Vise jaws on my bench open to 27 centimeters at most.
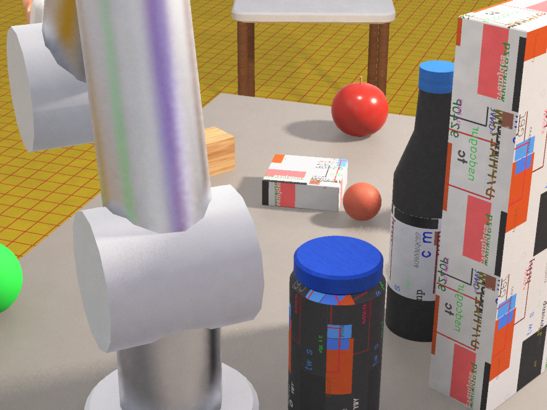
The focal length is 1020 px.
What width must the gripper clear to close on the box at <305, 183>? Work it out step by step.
Distance ~ 108.2 cm
Edge pixels: (264, 178), (345, 186)
Span in the image = sqrt((345 - 264)**2 + (186 - 178)**2) = 81 px
True span = distance * span in the image / focal length = 108.2 * 81 / 1020 = 8.6 cm
